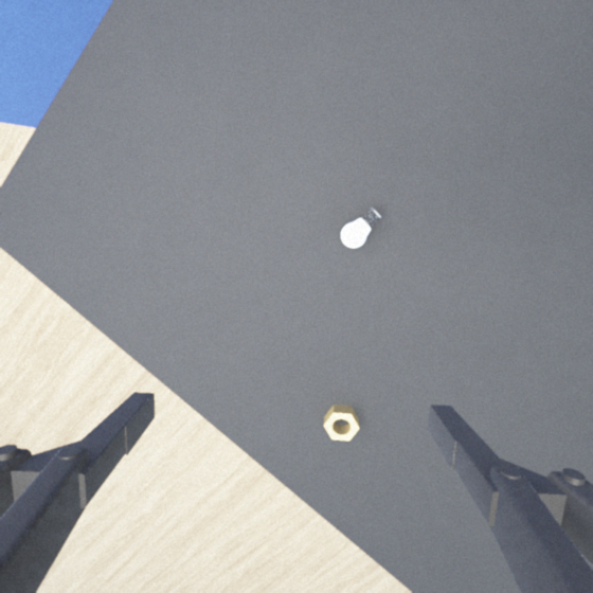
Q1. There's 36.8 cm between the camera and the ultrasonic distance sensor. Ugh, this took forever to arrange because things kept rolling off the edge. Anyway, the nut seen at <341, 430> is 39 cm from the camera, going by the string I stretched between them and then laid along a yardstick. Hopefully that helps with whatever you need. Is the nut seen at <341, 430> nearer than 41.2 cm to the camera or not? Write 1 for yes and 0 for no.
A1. 1

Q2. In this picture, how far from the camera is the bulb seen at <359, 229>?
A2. 32.3 cm.

